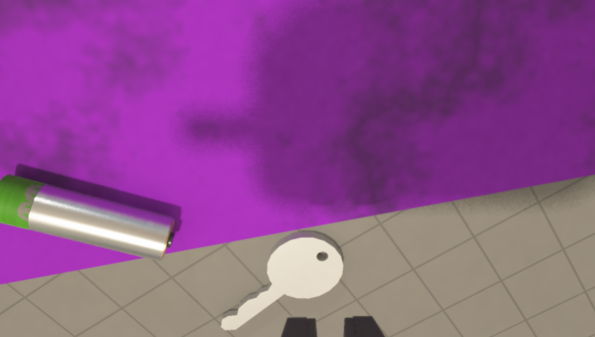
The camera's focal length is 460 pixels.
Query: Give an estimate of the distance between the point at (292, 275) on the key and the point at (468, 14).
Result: 9.7 centimeters
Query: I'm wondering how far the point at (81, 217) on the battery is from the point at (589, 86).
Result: 15.3 centimeters
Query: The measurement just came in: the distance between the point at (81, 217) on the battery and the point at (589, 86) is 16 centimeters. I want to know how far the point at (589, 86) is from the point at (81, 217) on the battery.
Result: 16 centimeters
